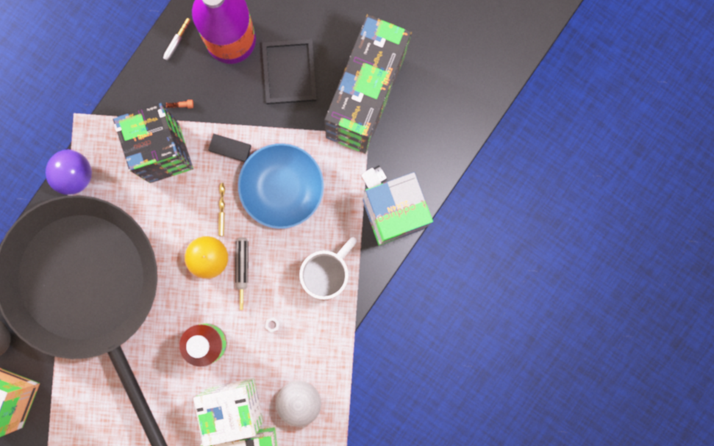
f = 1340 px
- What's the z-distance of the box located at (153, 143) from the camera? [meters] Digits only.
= 1.8
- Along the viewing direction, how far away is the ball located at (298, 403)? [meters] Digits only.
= 1.92
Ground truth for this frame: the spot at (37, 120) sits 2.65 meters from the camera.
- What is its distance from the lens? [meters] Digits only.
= 2.65
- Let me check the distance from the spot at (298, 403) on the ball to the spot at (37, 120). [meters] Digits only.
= 1.02
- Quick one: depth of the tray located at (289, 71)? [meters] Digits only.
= 2.02
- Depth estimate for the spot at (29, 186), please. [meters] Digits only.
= 2.64
